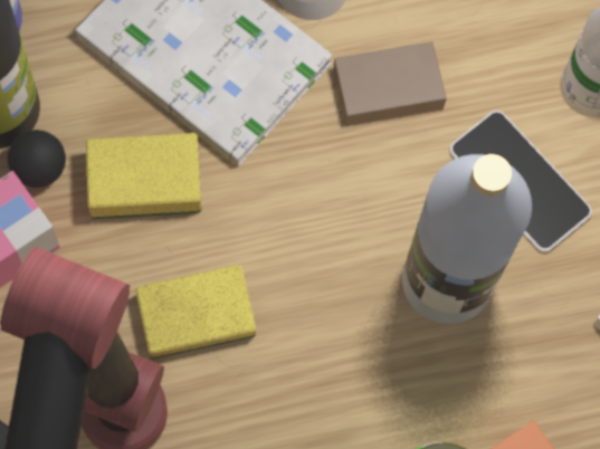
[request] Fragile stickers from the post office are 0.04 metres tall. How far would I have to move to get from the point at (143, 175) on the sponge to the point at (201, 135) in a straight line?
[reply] 0.08 metres
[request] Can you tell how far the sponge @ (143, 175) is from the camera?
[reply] 1.62 metres
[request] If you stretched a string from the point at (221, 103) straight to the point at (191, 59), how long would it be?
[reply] 0.06 metres
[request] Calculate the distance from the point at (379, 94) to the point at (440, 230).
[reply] 0.29 metres
